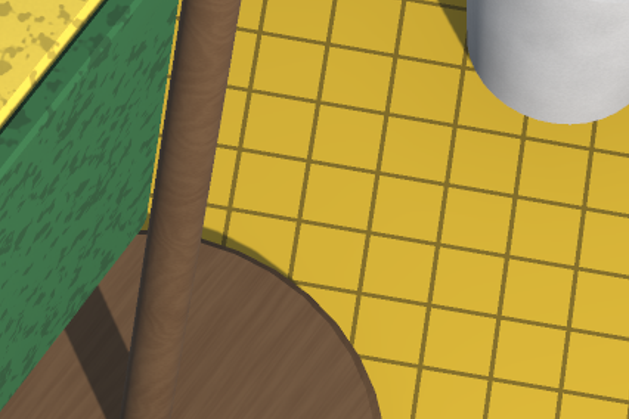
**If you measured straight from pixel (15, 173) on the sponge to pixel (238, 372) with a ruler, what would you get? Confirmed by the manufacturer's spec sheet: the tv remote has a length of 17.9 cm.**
35.7 cm

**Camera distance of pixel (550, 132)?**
134.4 cm

